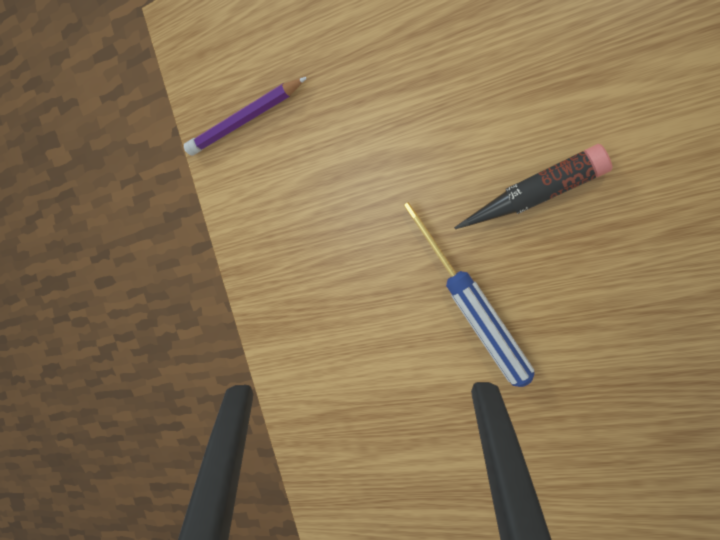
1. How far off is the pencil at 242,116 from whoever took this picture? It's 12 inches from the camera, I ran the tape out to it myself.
12 inches
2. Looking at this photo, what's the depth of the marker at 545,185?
~9.6 inches
